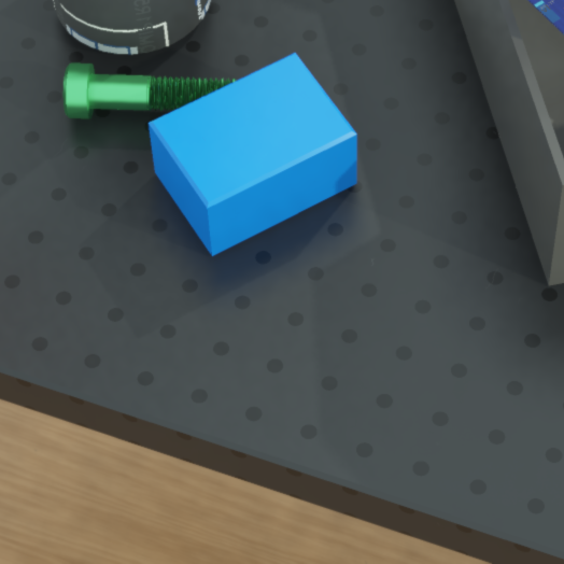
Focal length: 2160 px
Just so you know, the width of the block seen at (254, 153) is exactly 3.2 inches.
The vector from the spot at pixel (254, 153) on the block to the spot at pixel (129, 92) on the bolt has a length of 3 inches.
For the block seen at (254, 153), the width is 3.2 inches.
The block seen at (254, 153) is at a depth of 35.5 inches.
